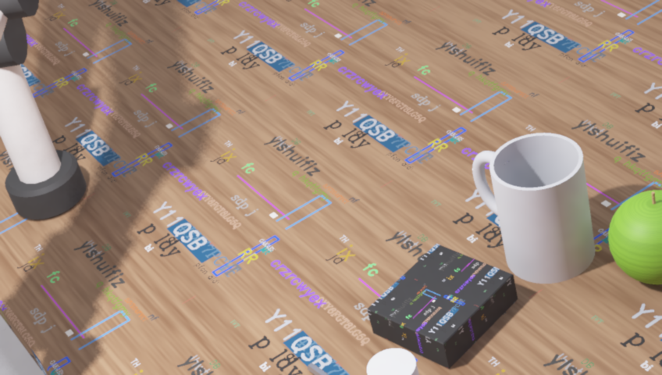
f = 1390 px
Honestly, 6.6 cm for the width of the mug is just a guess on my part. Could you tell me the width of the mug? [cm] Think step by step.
Depth ≈ 106.4 cm
Endpoints: (499, 225), (587, 190)
Span in pixels = √((587 - 499)² + (225 - 190)²) = 95 px
Physical span = depth × span in pixels / focal length = 106.4 × 95 / 1390 = 7.3 cm
